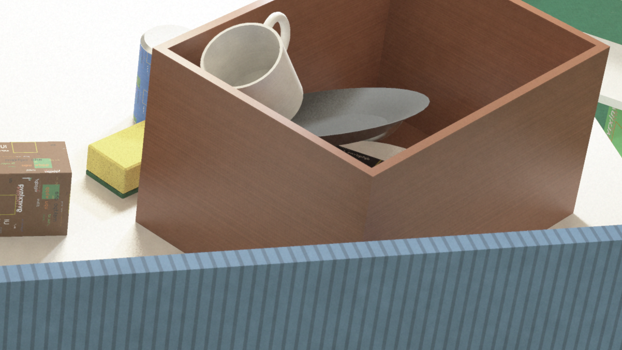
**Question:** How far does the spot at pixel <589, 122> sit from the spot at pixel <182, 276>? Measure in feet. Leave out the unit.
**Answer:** 3

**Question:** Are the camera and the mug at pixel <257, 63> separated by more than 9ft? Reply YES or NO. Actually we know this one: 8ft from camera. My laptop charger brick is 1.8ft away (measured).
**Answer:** NO

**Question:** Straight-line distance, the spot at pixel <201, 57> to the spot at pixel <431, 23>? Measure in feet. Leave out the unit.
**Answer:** 1

